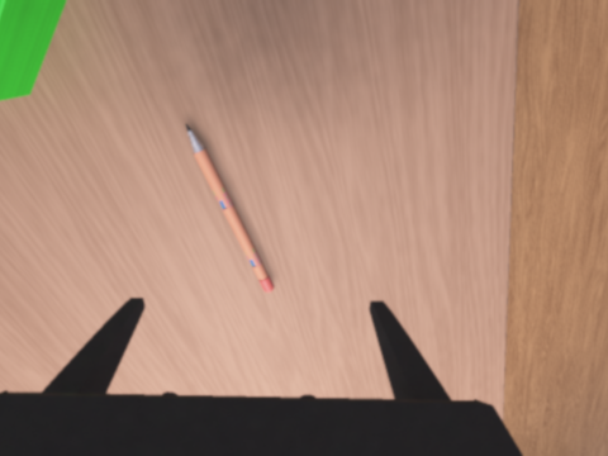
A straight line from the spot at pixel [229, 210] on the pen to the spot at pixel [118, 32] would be 5 inches long.
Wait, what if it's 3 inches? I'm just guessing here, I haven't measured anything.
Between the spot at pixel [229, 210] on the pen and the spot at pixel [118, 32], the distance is 5 inches.
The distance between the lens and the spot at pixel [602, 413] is 65 inches.
